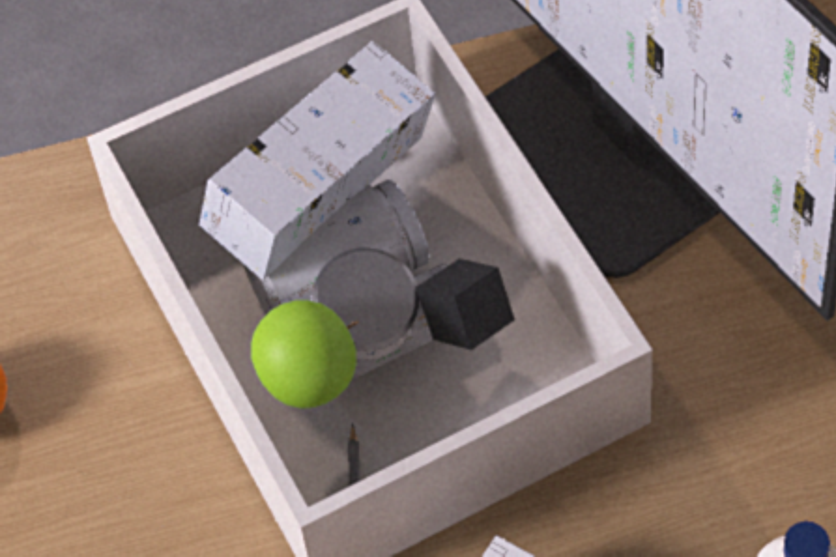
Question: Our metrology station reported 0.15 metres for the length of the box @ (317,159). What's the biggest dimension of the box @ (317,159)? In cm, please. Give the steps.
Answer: Physical size ≈ 15.0 cm, as given
Answer: 15.0 cm
